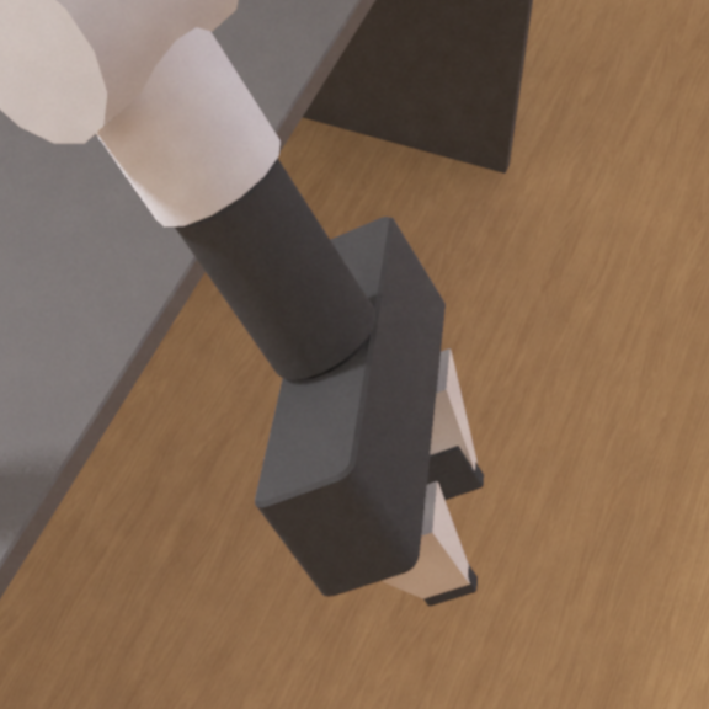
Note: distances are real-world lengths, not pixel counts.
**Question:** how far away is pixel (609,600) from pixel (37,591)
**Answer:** 0.656 m.

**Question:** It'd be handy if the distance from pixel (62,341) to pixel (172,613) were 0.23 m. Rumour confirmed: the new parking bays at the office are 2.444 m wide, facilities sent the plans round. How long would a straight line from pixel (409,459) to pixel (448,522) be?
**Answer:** 0.035 m.

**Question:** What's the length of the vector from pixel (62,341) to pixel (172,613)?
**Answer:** 0.753 m.

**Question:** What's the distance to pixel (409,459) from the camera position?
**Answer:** 0.535 m.

